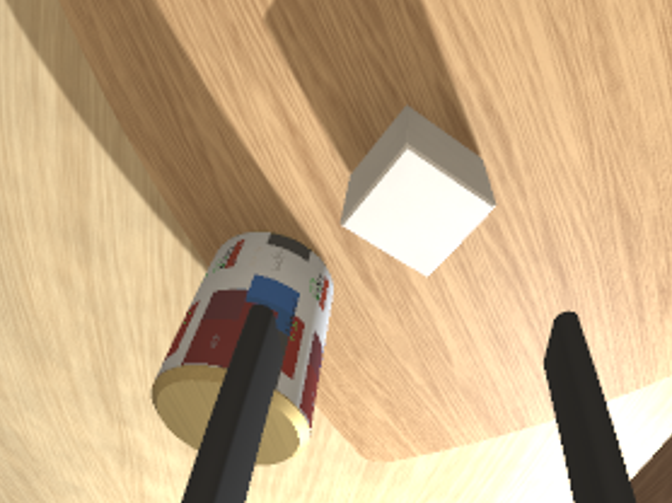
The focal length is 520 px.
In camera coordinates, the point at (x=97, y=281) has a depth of 34.5 cm.
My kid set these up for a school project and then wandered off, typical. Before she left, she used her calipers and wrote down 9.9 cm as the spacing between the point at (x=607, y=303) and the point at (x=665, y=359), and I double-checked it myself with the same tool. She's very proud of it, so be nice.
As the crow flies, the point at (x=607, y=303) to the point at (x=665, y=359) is 9.9 cm.
